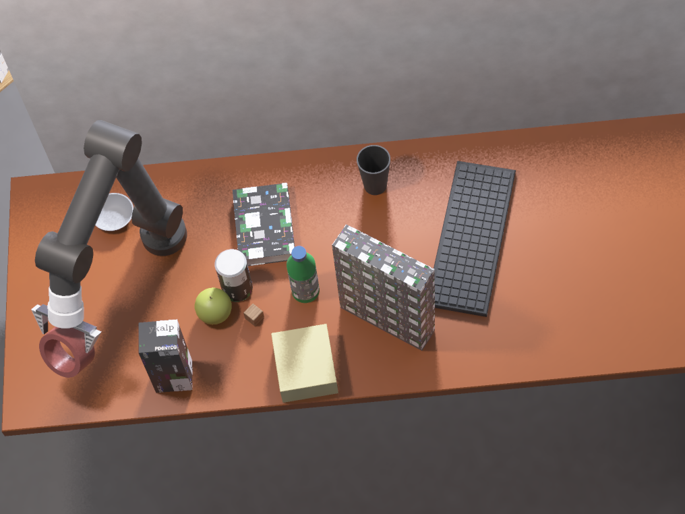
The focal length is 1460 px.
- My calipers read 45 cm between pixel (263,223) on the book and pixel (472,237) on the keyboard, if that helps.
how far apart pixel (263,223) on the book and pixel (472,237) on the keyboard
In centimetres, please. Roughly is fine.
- I get 45 cm.
